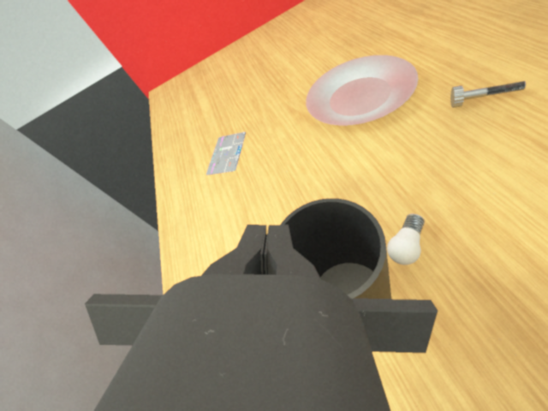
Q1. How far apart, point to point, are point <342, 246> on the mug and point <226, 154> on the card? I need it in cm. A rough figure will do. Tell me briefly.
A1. Approximately 27 centimeters.

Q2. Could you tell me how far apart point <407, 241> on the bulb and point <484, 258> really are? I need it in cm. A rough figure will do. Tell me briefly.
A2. roughly 7 centimeters

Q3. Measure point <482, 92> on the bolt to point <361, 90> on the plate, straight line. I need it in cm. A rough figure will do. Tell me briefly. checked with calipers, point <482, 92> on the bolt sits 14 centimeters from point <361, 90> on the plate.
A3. 14 centimeters

